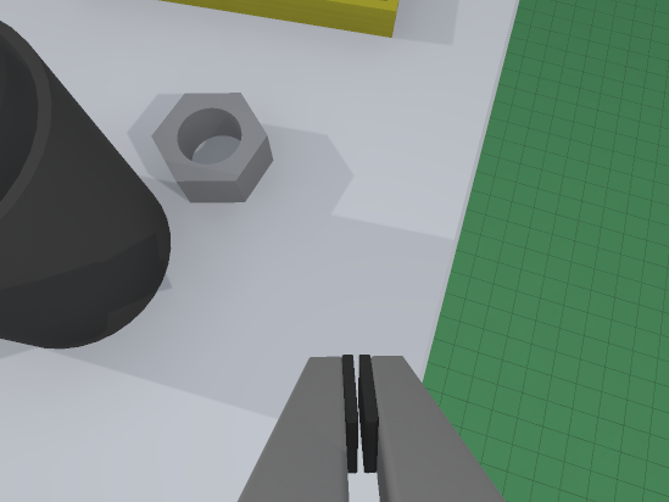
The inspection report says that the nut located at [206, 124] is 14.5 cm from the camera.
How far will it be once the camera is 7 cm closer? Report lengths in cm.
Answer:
7.5 cm
